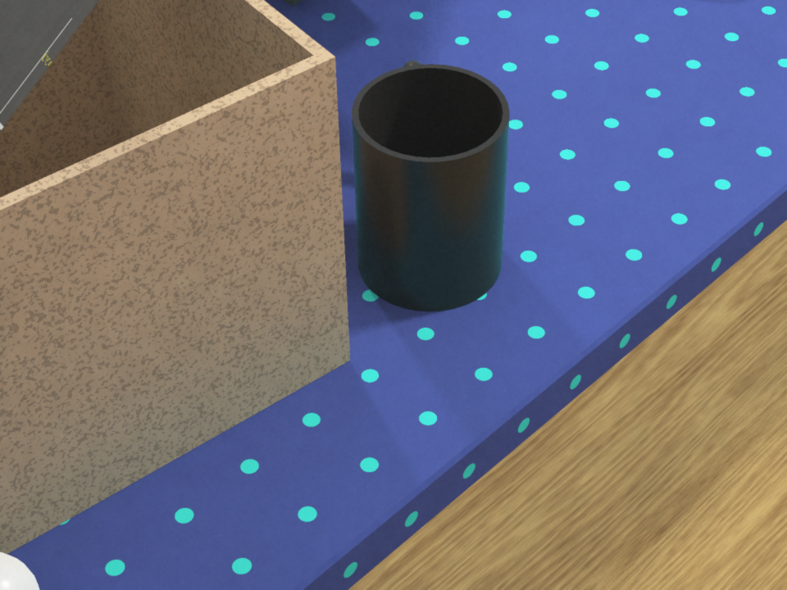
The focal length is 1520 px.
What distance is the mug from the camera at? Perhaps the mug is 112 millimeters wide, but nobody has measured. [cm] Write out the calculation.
True size ≈ 6.8 cm
Endpoints: (355, 182), (505, 190)
Size in pixels = sqrt((505 - 355)^2 + (190 - 182)^2) = 150 px
Distance = focal length * true size / size in pixels = 1520 * 6.8 / 150 = 68.9 cm
